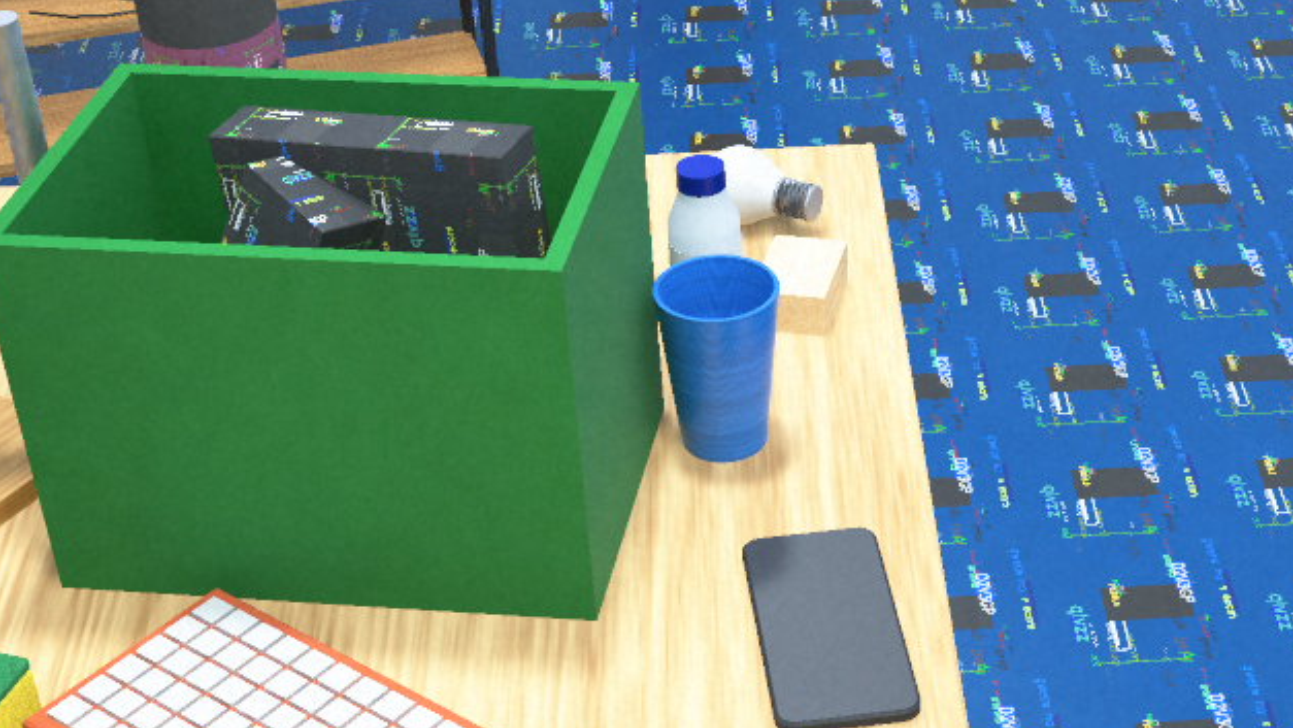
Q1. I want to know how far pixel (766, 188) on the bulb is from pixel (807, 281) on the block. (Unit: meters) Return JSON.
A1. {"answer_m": 0.11}

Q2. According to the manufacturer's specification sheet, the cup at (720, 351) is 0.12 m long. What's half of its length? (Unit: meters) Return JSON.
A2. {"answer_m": 0.06}

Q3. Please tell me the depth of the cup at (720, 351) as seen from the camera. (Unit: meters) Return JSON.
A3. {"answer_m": 1.34}

